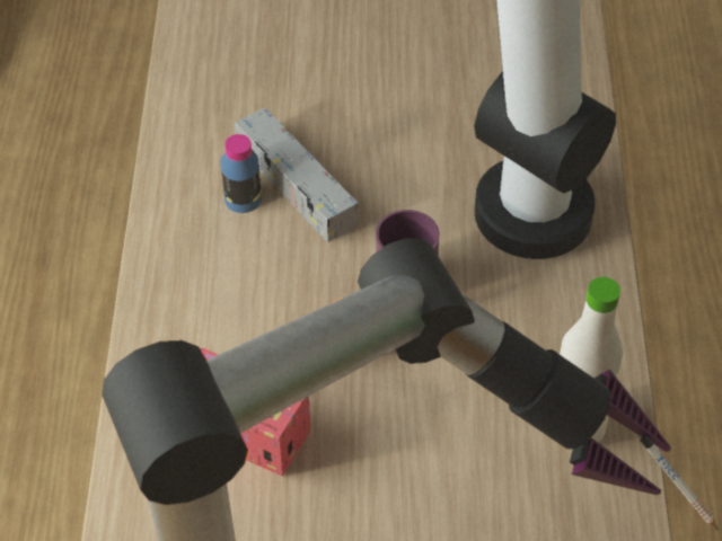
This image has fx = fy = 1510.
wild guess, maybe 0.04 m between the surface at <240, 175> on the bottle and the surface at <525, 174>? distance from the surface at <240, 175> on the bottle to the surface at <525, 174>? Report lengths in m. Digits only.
0.32
